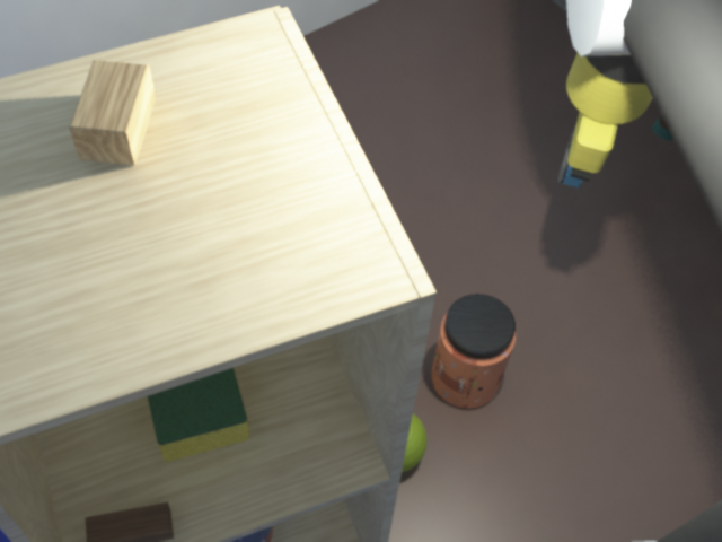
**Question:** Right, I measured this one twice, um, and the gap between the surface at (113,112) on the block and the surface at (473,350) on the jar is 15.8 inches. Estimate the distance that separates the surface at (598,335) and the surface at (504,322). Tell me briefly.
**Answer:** I get 5.8 inches.

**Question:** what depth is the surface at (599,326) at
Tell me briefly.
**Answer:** The depth is 34.2 inches.

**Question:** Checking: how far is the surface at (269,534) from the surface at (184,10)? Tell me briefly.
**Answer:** It comes to 19.8 inches.

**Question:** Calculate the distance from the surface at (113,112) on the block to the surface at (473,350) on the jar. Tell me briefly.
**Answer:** Based on your figure, 15.8 inches.

